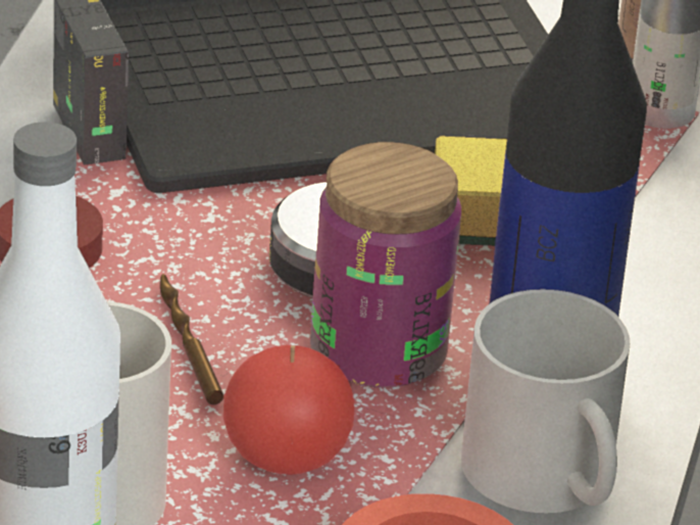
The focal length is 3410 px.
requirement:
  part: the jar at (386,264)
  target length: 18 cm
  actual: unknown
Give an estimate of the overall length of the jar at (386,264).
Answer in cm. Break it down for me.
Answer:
Distance ≈ 196.4 cm
Edge pixels: (375, 386), (395, 143)
Size in the image = √((395 - 375)² + (386 - 143)²) = 244 px
True size = distance · size in the image / focal length = 196.4 · 244 / 3410 = 14.1 cm
